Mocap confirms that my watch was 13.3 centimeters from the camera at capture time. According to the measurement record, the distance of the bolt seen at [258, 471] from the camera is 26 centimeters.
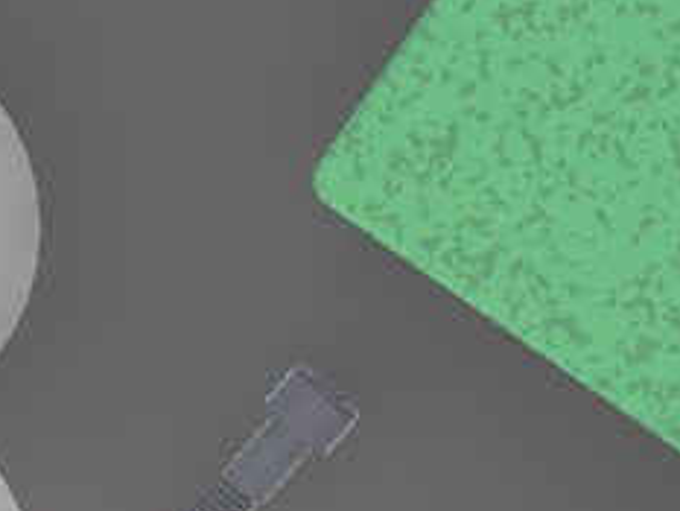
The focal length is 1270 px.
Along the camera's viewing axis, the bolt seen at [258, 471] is 26 centimeters out.
